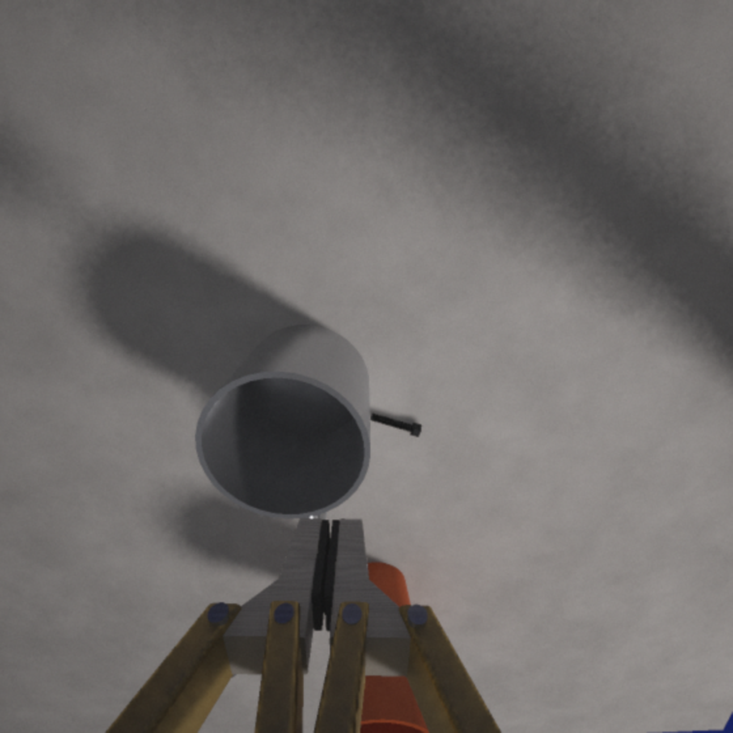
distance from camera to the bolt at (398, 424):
25 cm
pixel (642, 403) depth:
25 cm
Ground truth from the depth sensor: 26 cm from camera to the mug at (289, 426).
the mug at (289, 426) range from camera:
26 cm
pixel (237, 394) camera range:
22 cm
